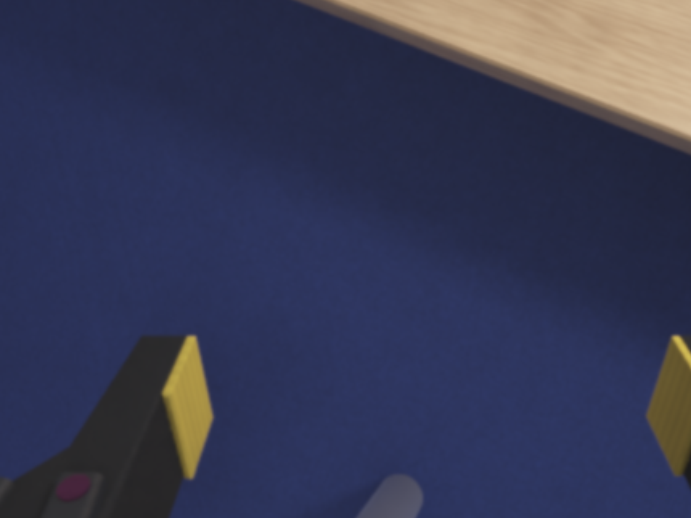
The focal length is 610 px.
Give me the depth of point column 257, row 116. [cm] Maybe 130 centimeters.
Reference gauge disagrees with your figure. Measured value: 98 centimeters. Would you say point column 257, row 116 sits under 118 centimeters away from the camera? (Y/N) Y
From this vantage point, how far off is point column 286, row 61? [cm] That's 97 centimeters.
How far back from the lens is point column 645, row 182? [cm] 80 centimeters.
